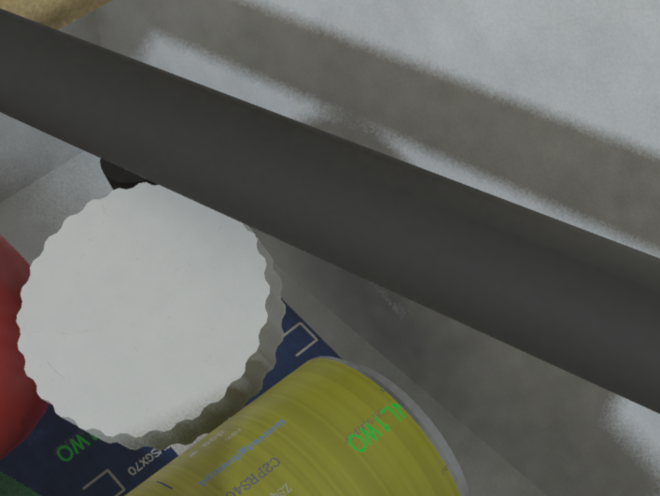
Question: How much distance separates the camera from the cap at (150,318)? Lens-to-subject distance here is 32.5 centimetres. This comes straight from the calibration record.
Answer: 32.5 centimetres

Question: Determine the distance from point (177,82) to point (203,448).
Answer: approx. 9.7 centimetres

